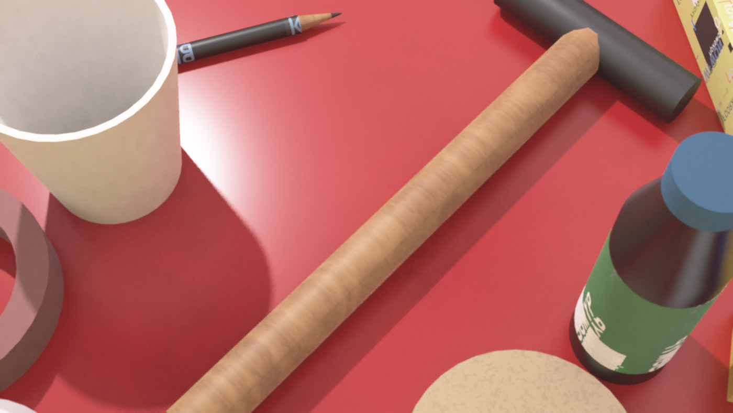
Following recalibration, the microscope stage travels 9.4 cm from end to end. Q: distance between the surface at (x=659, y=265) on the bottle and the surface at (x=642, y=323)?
I'd say 4.1 cm.

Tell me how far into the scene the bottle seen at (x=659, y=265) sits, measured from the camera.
Maybe 34.4 cm.

